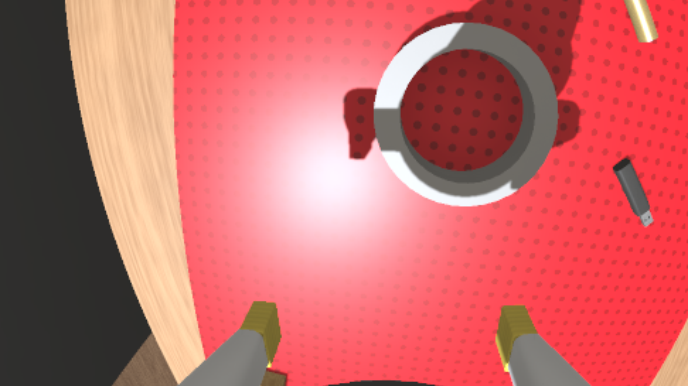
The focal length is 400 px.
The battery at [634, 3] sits 0.177 meters from the camera.
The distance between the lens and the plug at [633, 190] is 0.22 meters.
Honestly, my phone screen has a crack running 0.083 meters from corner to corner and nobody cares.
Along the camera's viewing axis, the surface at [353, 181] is 0.257 meters out.
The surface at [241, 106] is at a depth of 0.25 meters.
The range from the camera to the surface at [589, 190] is 0.235 meters.
